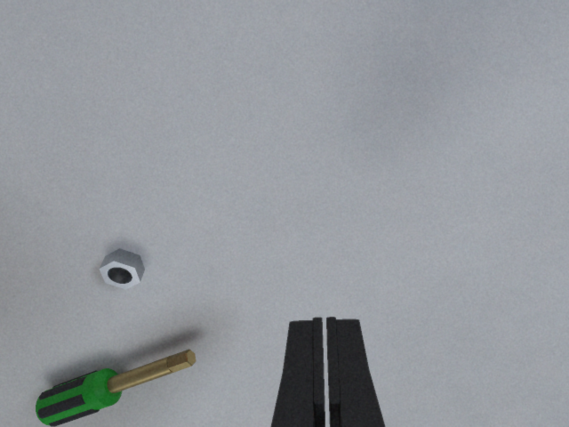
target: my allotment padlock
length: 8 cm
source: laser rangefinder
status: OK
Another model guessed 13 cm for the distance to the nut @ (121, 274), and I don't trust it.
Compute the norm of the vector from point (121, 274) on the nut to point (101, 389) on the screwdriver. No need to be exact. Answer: Somewhere around 6 cm.
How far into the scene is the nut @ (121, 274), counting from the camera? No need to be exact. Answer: It's about 18 cm away.
